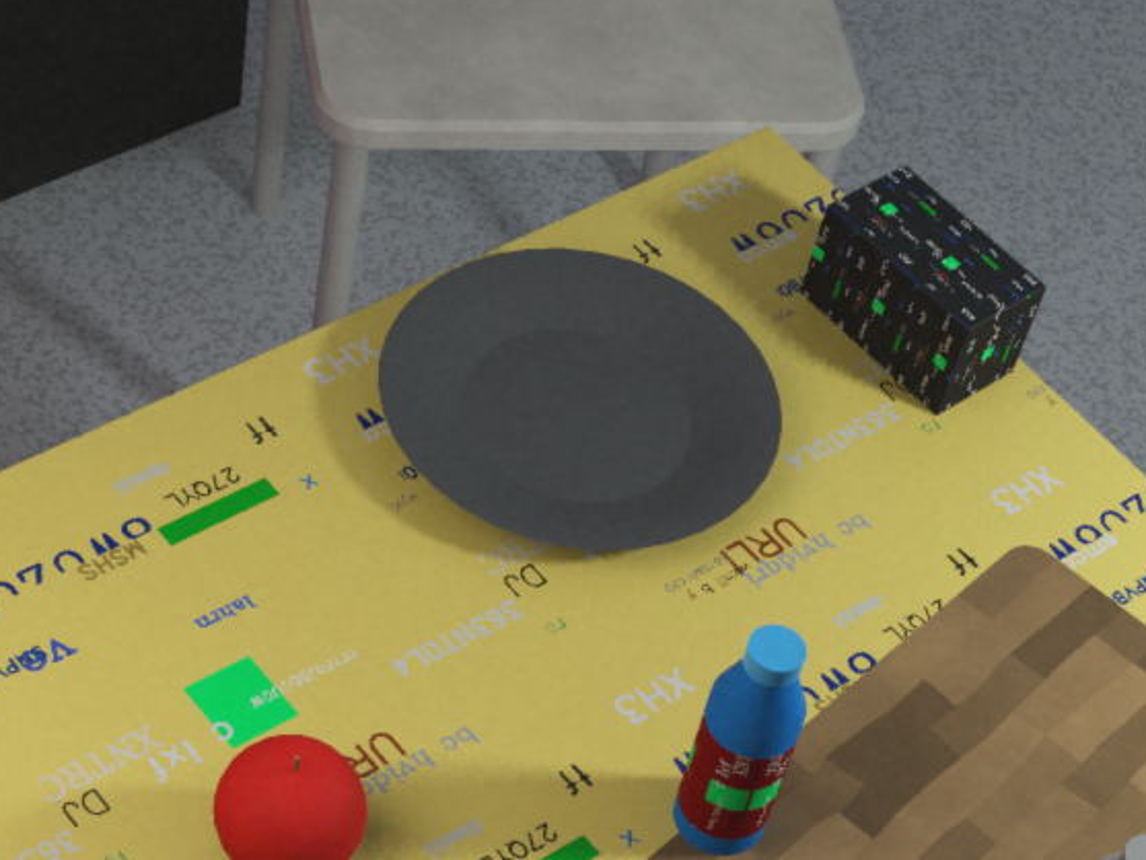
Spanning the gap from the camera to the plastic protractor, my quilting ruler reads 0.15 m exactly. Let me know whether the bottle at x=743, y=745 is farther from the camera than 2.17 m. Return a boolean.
false
